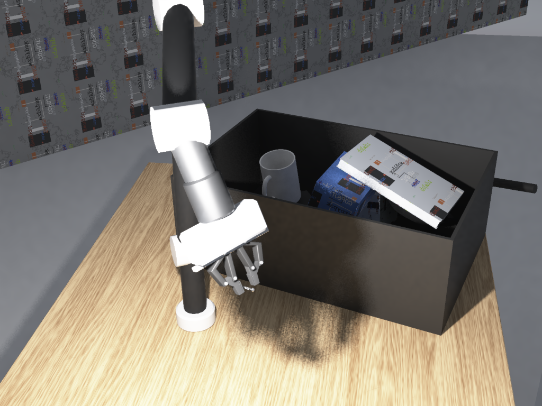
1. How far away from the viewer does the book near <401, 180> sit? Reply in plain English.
I'd estimate 154 cm.
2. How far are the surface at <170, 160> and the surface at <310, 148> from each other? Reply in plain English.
Somewhere around 232 cm.
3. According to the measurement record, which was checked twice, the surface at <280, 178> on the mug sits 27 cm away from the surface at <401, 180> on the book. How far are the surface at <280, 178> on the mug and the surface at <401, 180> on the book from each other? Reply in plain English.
According to the information above, 27 cm.
